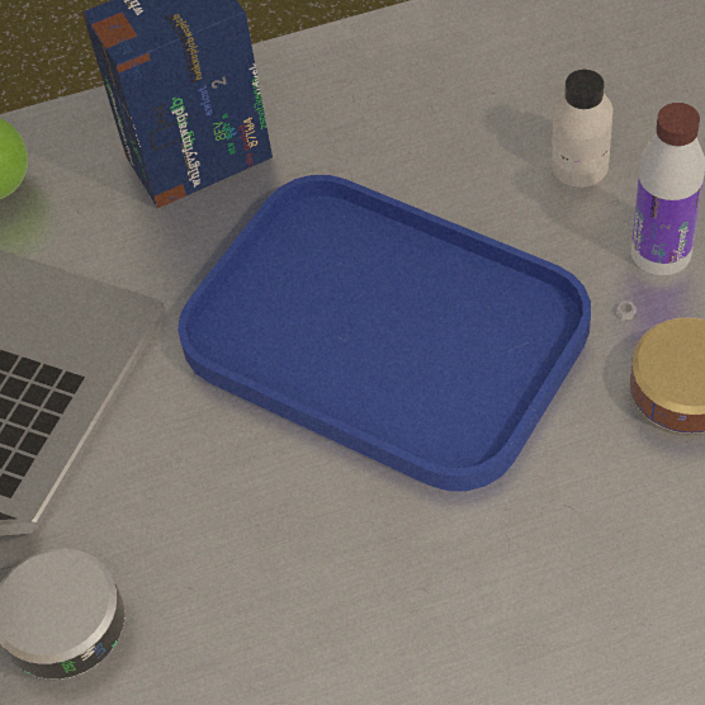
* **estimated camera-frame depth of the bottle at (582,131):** 122.6 cm.
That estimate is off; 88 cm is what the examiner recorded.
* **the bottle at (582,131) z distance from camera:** 88 cm.
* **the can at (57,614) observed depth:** 75.4 cm.
